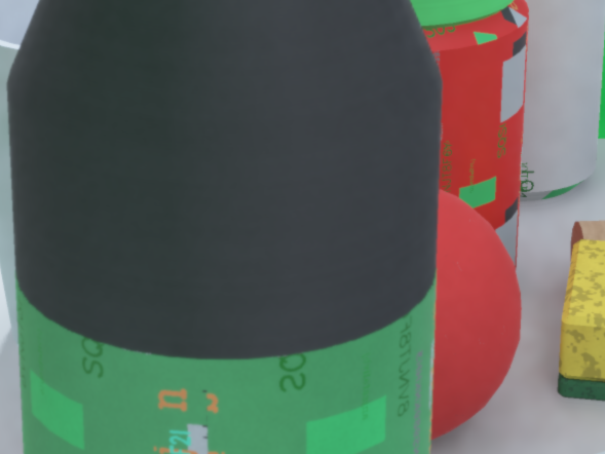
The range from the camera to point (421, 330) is 40.3 cm.
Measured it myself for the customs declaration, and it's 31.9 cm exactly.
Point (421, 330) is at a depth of 31.9 cm.
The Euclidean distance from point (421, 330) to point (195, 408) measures 3.6 cm.
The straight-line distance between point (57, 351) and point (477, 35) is 24.9 cm.
